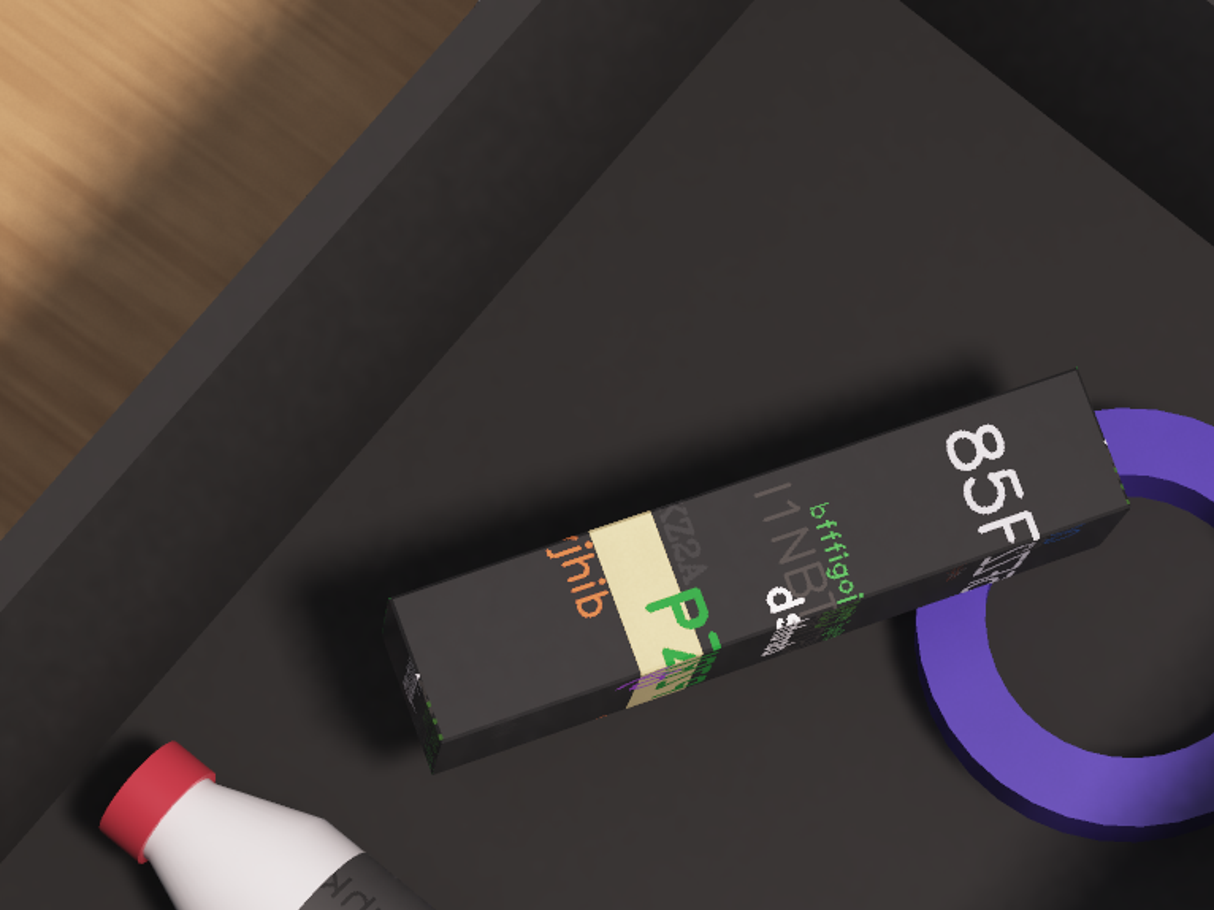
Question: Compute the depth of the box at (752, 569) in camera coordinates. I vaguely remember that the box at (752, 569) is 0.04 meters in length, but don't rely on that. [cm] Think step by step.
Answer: Physical span ≈ 18.8 cm
Edges: (402, 689), (1106, 447)
Span in the image = √((1106 - 402)² + (689 - 447)²) = 744 px
Focal length ≈ 5030 px
Distance from the camera = focal length · physical span / span in the image = 5030 · 18.8 / 744 = 127.1 cm
